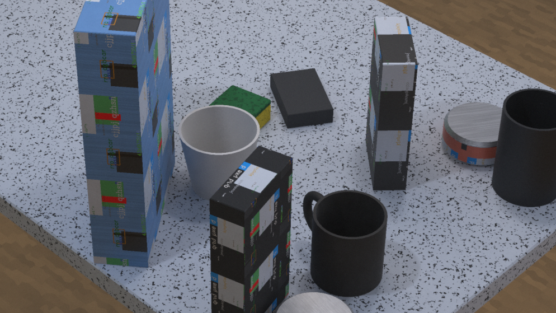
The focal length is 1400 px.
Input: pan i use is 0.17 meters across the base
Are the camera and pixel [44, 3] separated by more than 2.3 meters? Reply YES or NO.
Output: NO
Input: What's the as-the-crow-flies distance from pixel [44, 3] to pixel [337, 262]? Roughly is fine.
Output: 0.7 meters
